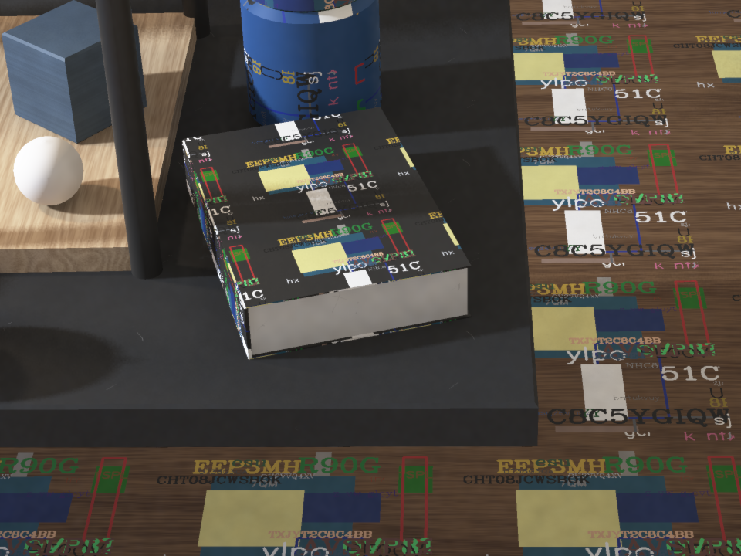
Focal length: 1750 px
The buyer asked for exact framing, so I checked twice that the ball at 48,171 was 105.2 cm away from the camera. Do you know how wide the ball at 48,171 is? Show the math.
Depth ≈ 105.2 cm (your figure)
Edges: (14, 171), (82, 171)
Size in the image = 82 - 14 = 68 px
True size = depth · size in the image / focal length = 105.2 · 68 / 1750 = 4.1 cm
